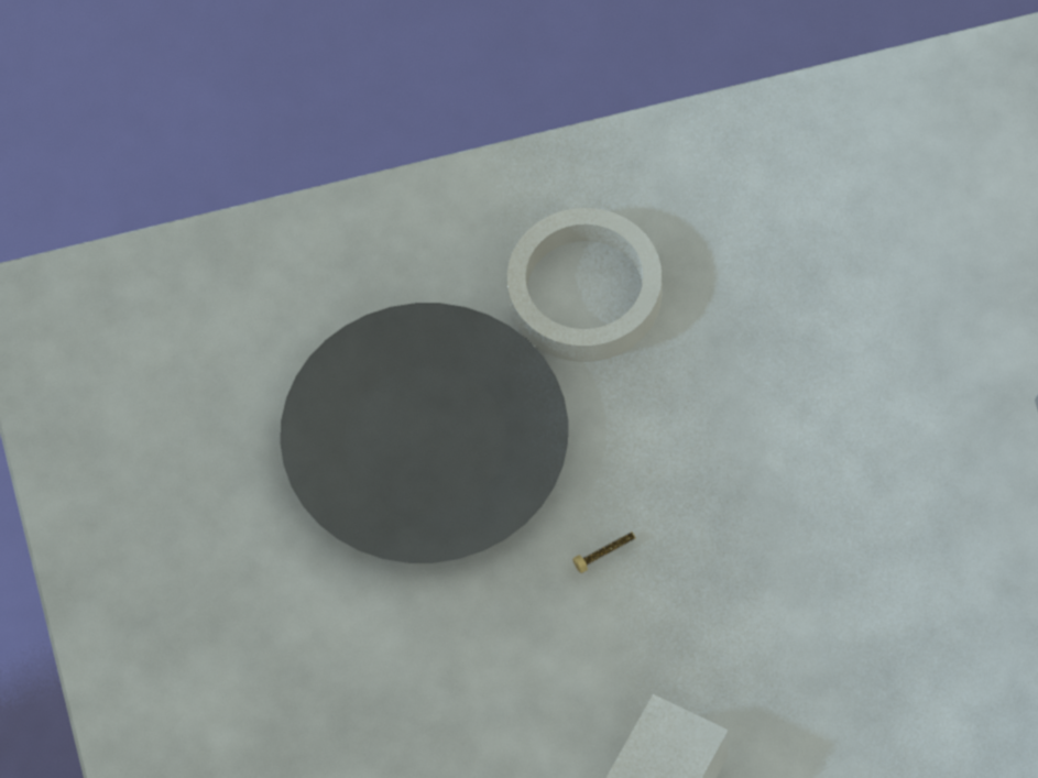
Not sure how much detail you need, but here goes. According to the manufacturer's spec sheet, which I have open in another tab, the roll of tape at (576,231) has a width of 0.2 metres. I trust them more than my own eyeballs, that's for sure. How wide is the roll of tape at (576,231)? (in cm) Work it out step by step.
Physical size ≈ 20.0 cm (given)
No estimate is needed, so the answer is 20.0 cm.
